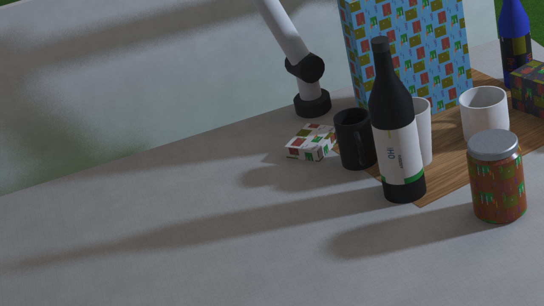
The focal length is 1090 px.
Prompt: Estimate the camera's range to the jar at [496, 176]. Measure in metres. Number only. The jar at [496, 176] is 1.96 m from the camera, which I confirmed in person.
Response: 1.96

